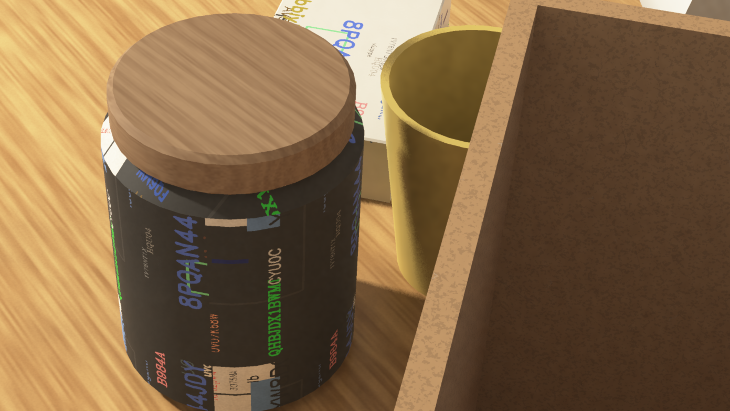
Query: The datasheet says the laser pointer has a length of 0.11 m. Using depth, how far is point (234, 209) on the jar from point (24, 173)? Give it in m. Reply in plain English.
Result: That's roughly 0.184 m.
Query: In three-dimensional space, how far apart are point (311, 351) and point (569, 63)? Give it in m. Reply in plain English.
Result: roughly 0.143 m
